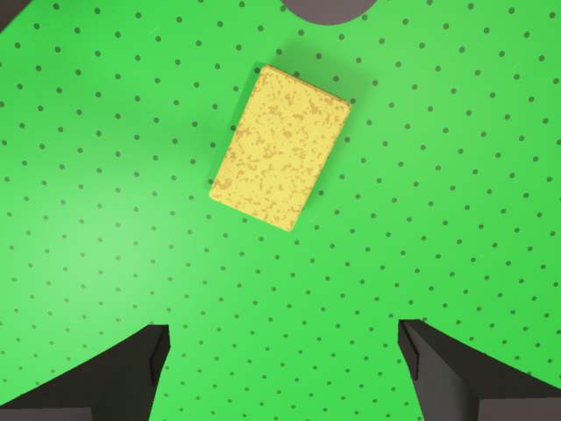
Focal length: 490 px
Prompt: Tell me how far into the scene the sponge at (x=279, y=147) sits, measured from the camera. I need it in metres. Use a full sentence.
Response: The sponge at (x=279, y=147) is at a depth of 0.377 m.

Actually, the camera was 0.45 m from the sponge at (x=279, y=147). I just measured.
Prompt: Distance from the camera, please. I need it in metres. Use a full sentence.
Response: The camera depth at the sponge at (x=279, y=147) is 0.45 m.

